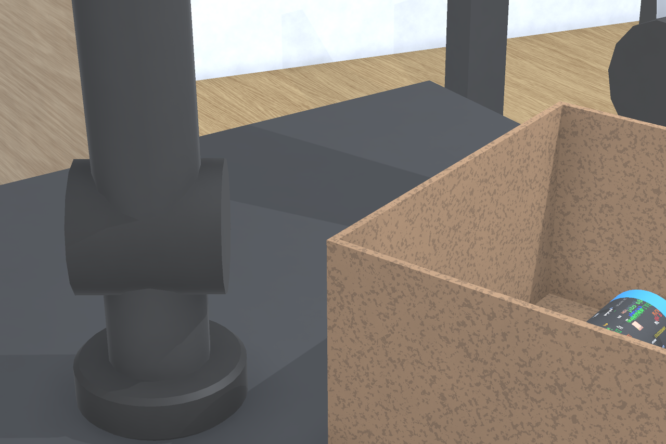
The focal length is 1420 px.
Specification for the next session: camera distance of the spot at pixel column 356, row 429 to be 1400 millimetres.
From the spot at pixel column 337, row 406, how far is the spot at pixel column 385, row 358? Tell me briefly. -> Just about 64 millimetres.
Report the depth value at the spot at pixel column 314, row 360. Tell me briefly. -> Maybe 1086 millimetres.
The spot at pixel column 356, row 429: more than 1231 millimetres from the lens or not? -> no
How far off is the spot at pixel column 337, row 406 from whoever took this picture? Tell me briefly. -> 941 millimetres from the camera.
